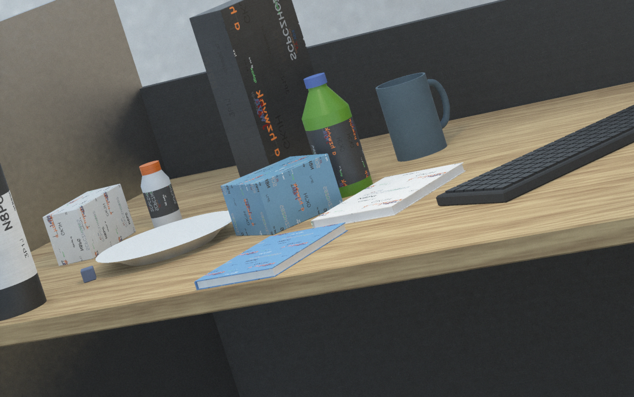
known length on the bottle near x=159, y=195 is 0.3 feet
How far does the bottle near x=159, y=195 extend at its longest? 0.3 feet.
